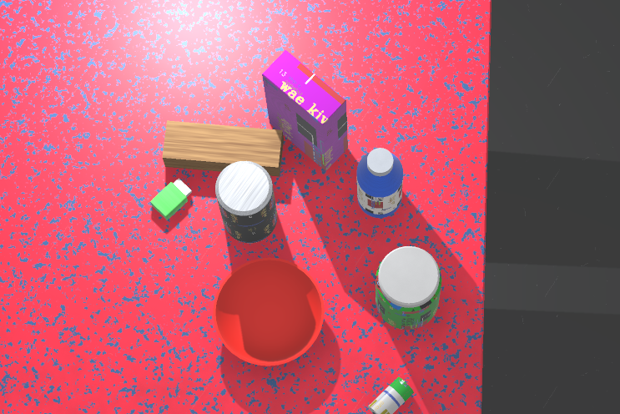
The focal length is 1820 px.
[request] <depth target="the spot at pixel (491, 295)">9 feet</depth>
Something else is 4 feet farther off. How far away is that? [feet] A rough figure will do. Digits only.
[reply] 13
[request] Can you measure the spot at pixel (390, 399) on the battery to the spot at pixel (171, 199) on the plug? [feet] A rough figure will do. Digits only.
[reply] 1
